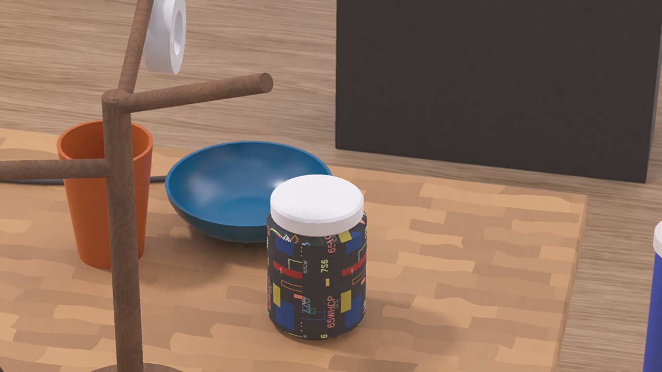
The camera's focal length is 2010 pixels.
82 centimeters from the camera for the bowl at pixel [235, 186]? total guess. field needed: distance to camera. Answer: 173 centimeters.
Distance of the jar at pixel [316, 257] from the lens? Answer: 150 centimeters.
